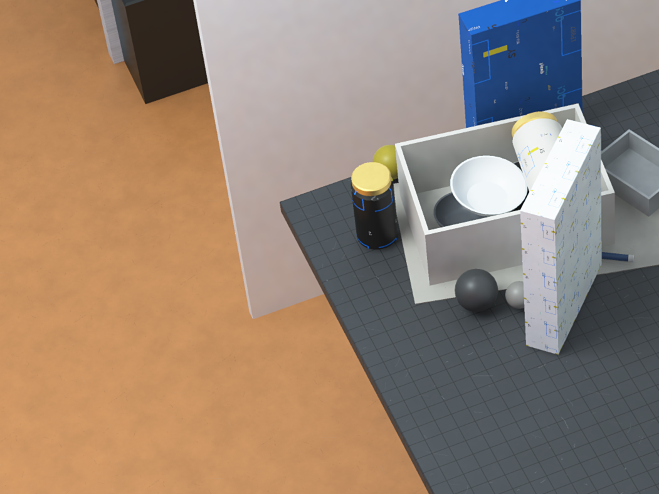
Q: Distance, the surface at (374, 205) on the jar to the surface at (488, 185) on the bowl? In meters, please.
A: 0.19
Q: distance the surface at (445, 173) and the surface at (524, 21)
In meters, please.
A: 0.3
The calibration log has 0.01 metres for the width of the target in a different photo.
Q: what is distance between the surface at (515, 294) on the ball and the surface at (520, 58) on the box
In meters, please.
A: 0.38
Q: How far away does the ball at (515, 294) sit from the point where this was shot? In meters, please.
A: 3.66
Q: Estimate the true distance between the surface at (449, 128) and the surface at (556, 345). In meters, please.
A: 0.87
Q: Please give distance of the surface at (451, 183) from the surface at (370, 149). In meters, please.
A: 0.63
